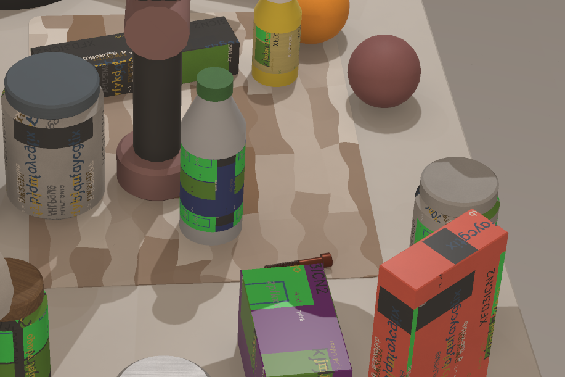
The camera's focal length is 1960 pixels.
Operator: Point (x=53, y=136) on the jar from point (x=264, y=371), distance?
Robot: 0.31 m.
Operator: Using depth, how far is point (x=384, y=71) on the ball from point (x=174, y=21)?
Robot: 0.26 m.
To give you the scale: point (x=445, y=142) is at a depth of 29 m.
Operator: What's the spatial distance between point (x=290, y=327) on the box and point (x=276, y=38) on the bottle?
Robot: 0.41 m.
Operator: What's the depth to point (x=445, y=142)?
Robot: About 1.8 m, going by the photo. Is 29 m a typo?
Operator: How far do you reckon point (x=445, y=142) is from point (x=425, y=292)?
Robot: 0.43 m.
